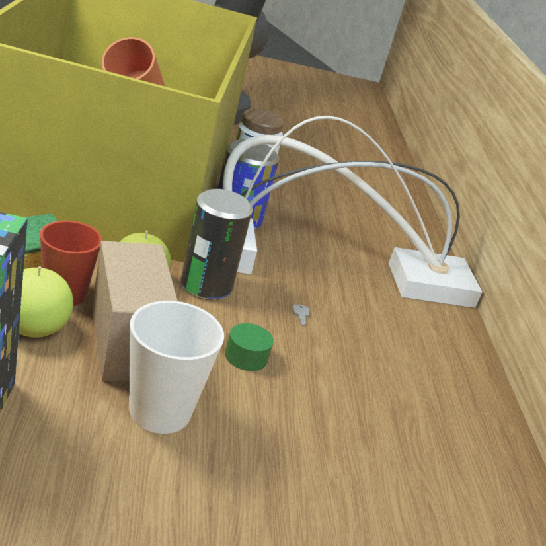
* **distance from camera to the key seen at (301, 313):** 993 mm
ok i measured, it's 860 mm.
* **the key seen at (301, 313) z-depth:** 860 mm
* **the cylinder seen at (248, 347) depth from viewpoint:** 752 mm
